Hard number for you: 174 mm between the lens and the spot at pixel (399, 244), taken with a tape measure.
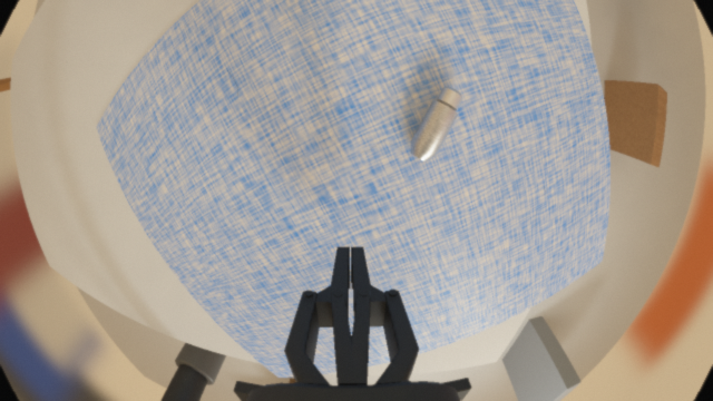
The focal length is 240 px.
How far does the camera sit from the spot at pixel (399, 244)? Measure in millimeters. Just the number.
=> 174
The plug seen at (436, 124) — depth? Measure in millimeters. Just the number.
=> 126
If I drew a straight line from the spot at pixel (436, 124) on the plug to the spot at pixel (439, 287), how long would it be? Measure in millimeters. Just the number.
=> 135
